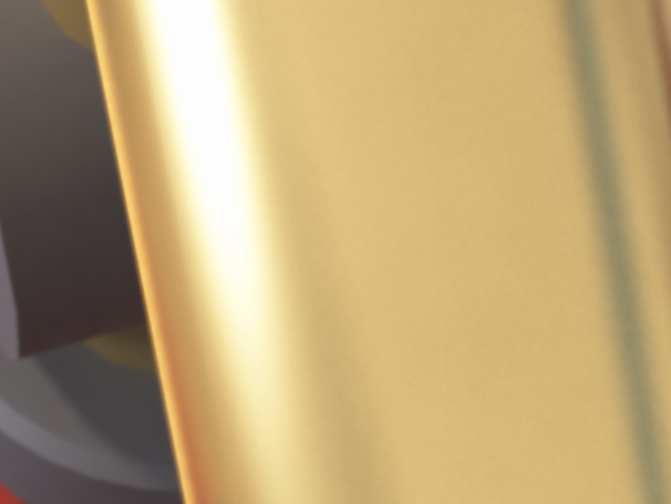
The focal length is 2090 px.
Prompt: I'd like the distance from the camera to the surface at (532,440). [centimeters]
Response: Close to 24.5 centimeters.

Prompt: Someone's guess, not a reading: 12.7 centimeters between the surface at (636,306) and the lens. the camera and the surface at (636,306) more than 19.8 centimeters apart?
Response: Yes.

